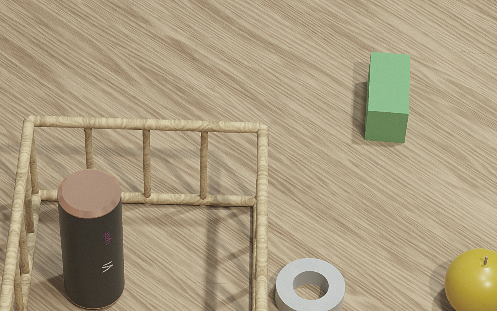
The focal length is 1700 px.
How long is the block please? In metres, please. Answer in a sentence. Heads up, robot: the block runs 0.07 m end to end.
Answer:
Along its longest axis, the block measures 0.07 m.
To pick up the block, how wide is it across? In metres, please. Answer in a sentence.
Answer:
For the block, the width is 0.03 m.
